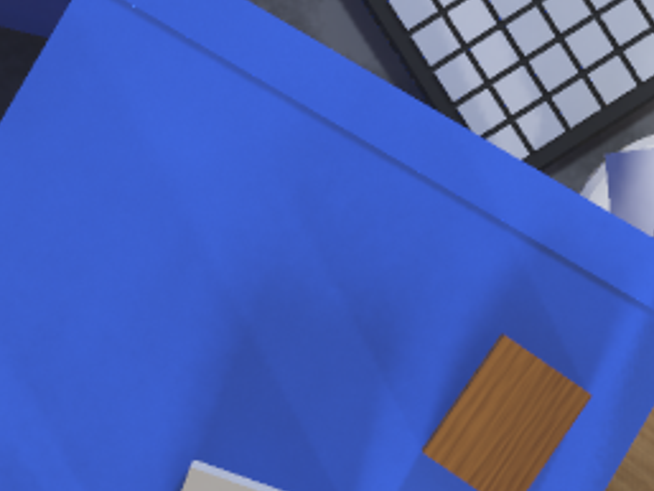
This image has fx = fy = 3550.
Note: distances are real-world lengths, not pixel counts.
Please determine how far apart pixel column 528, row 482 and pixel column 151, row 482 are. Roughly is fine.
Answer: 4 inches
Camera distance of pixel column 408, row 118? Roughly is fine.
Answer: 38 inches
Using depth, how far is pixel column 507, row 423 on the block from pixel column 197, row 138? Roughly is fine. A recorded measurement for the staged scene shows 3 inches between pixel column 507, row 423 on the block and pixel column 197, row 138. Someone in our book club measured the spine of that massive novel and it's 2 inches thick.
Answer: 3 inches
